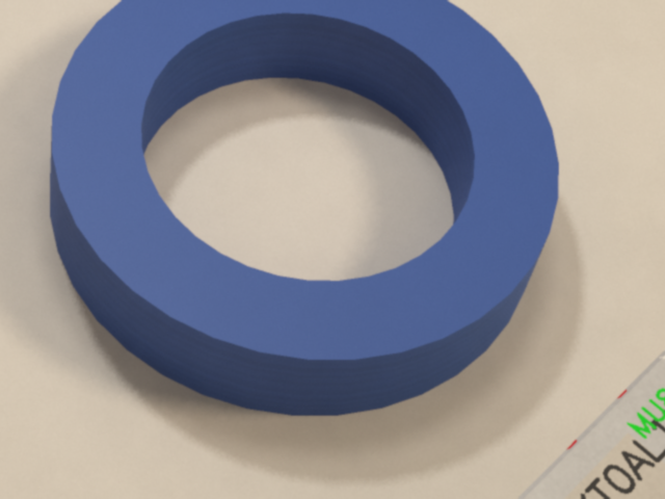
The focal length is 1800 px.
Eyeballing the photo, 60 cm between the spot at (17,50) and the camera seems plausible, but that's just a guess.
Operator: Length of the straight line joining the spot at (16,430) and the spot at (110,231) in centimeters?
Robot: 4.7
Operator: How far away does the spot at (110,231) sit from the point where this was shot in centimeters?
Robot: 38.6
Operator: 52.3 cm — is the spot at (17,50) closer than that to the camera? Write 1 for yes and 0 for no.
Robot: 1
